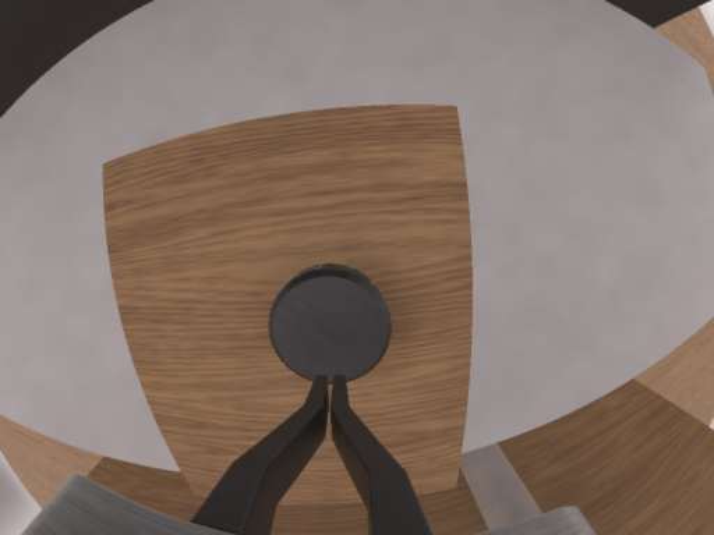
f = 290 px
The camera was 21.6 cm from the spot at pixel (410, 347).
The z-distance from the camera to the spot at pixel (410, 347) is 21.6 cm.
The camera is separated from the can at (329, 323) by 17.7 cm.
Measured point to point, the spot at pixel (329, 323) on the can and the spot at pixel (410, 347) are 7.5 cm apart.
